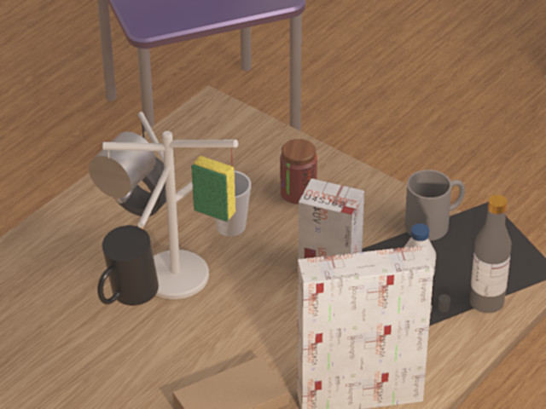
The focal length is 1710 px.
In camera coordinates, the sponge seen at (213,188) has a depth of 9.1 feet.
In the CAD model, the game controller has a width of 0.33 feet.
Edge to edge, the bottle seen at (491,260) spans 0.2 feet.
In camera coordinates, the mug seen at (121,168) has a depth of 9.2 feet.
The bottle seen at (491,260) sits 9.3 feet from the camera.
